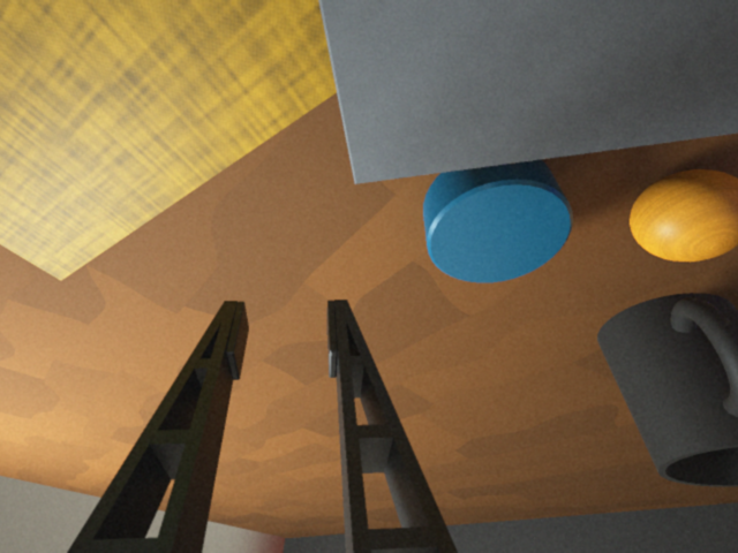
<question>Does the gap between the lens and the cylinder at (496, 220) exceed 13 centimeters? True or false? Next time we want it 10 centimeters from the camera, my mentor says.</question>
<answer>true</answer>
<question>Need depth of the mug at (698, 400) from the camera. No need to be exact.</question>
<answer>about 19 centimeters</answer>
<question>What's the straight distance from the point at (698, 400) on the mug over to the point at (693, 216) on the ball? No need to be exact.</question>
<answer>about 10 centimeters</answer>
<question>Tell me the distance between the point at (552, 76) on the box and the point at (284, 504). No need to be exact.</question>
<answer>about 85 centimeters</answer>
